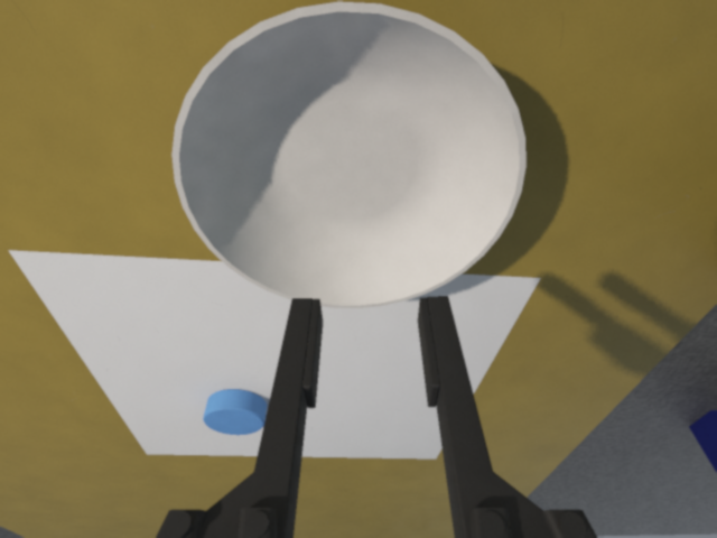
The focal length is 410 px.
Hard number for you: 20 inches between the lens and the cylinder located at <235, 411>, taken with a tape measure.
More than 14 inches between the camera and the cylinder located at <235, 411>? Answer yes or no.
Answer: yes
